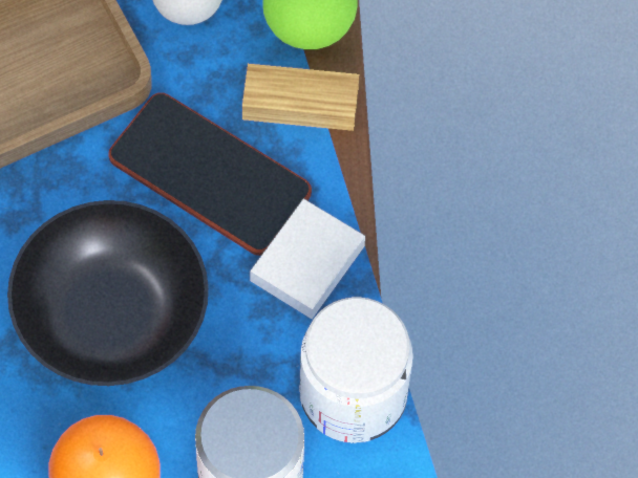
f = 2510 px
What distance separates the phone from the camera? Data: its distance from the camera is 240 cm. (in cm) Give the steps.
Distance = 240.0 cm (your figure)
There's nothing to calculate: the depth is 240.0 cm.
